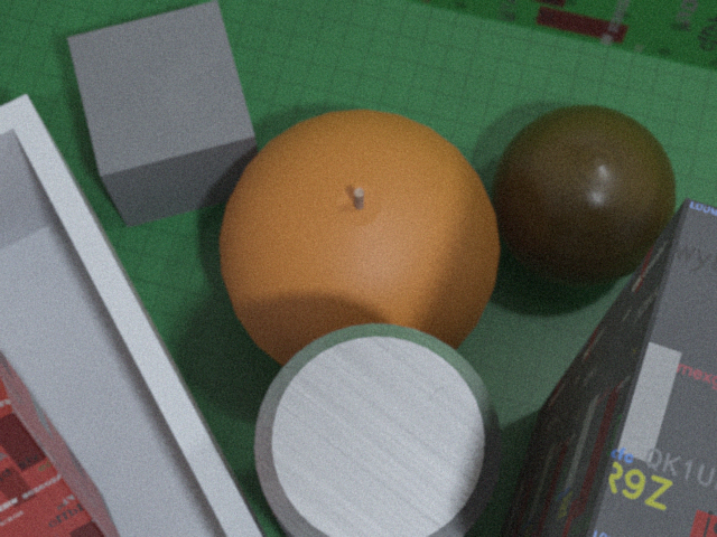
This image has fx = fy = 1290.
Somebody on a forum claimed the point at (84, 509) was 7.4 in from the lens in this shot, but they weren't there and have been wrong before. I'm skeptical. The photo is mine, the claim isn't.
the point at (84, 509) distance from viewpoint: 13.6 in
